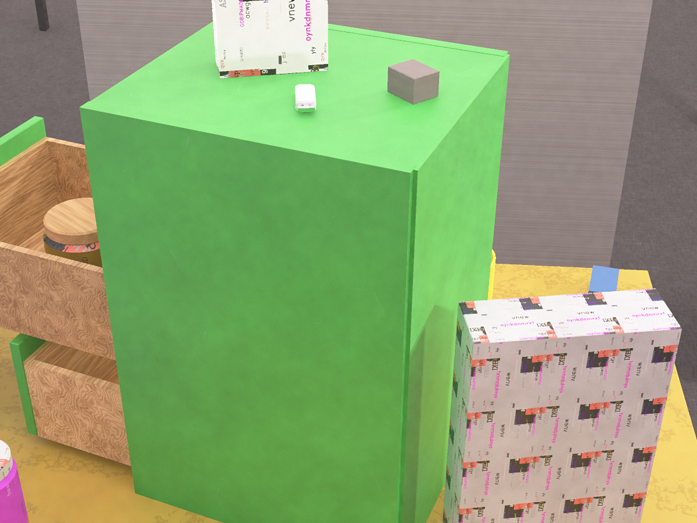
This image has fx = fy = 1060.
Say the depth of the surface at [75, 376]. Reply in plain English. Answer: Around 109.7 centimeters.
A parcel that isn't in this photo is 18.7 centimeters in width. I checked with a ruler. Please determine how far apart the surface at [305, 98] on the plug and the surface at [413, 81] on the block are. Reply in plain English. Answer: Roughly 9.1 centimeters in a straight line.
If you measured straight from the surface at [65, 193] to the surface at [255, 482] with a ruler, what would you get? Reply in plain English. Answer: Roughly 45.4 centimeters.
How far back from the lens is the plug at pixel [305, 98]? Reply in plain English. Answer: 87.5 centimeters from the camera.
